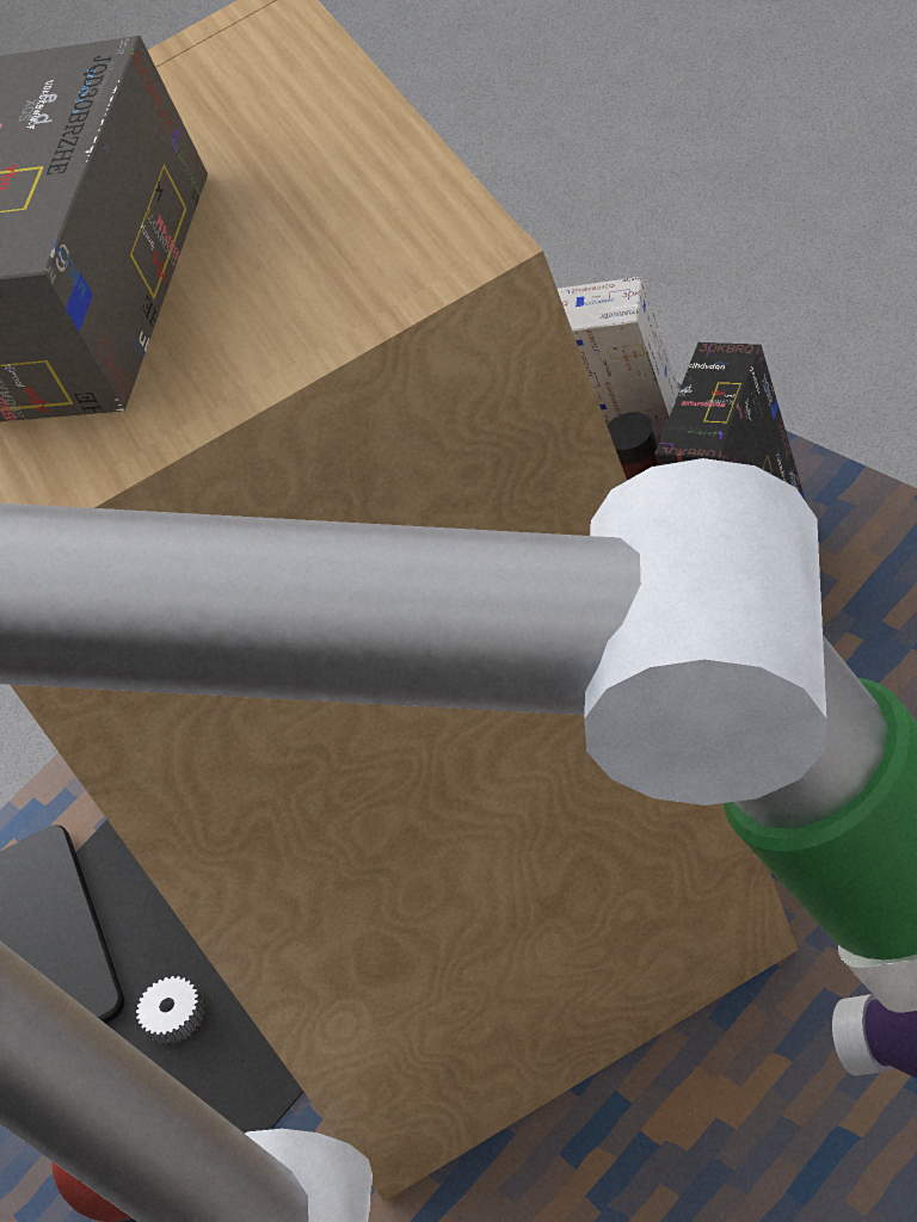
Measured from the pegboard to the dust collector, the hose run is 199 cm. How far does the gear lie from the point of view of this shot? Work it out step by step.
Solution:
Real size ≈ 3.7 cm
Opposite edges: (144, 1031), (196, 990)
Apparent size = √((196 − 144)² + (1031 − 990)²) = 66 px
Focal length ≈ 2360 px
Depth = focal length × real size / apparent size = 2360 × 3.7 / 66 = 132.3 cm
